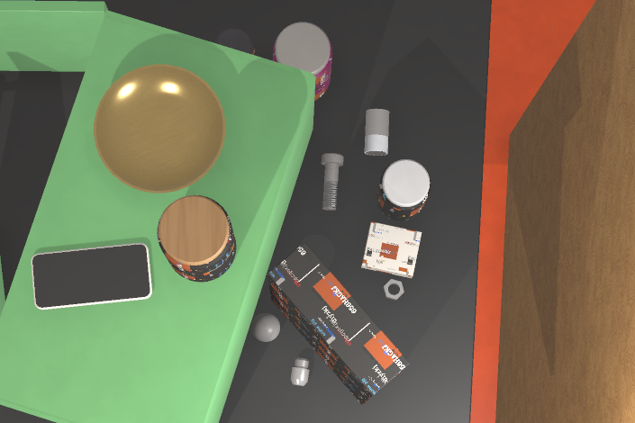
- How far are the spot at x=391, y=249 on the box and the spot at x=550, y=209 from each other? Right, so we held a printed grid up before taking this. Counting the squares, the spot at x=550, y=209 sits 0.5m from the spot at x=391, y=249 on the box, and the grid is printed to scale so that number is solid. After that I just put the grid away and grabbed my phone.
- 0.5m
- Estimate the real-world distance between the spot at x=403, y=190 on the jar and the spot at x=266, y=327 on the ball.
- 0.3m
